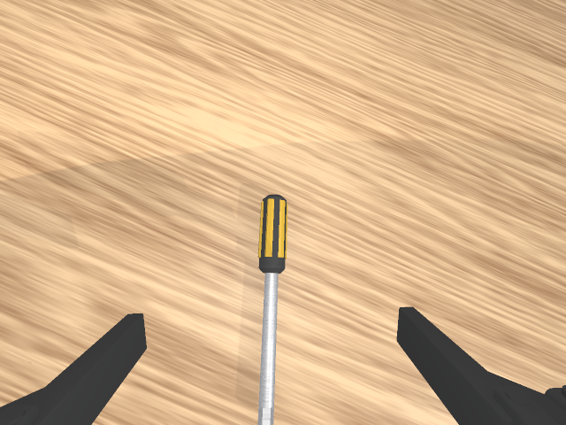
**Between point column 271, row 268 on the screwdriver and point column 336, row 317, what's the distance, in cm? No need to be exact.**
Between point column 271, row 268 on the screwdriver and point column 336, row 317, the distance is 6 cm.

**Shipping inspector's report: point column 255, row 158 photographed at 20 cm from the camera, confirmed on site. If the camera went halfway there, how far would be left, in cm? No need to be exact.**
Going by the figure you gave, it's 10 cm.

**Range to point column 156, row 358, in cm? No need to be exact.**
The z-distance from the camera to point column 156, row 358 is 15 cm.

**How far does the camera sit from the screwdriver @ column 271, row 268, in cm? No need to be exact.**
The scene depth at the screwdriver @ column 271, row 268 is 16 cm.

